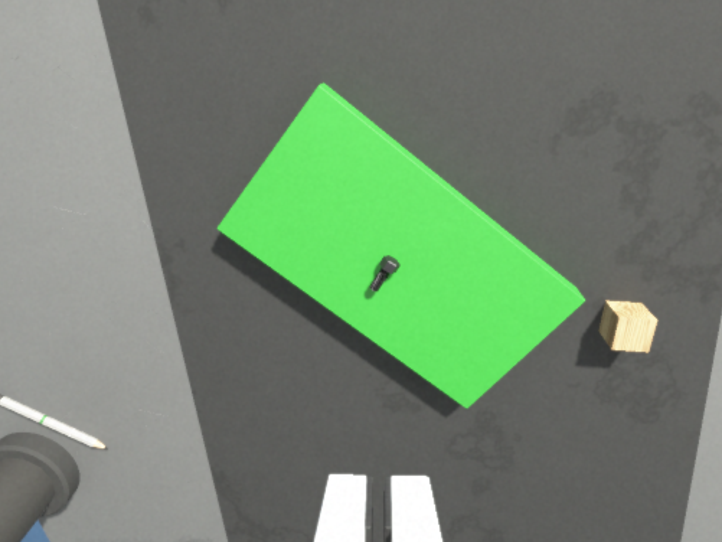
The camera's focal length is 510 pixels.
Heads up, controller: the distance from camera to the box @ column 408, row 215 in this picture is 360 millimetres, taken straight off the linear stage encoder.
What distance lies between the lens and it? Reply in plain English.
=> That's given as 360 millimetres.
